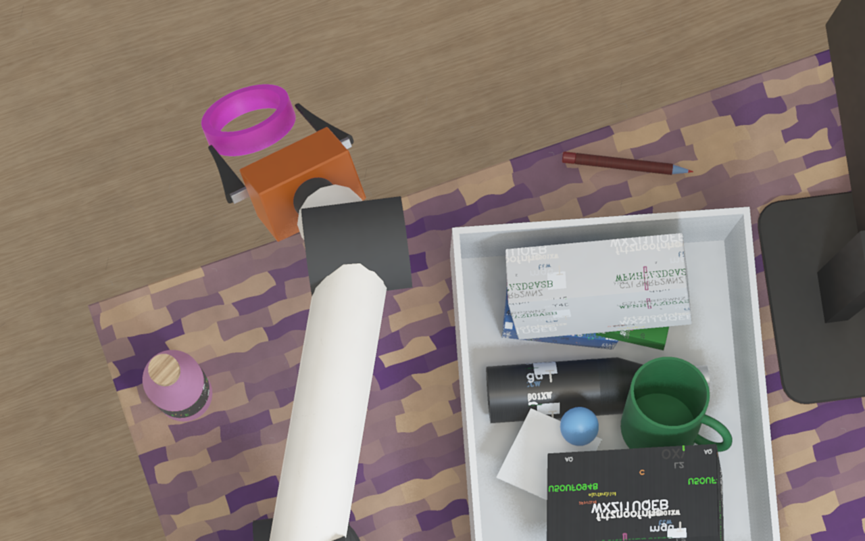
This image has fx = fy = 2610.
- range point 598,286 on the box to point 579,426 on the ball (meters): 0.16
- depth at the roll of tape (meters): 2.63
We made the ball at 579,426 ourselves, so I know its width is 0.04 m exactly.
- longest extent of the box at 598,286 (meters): 0.19
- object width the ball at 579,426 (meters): 0.04
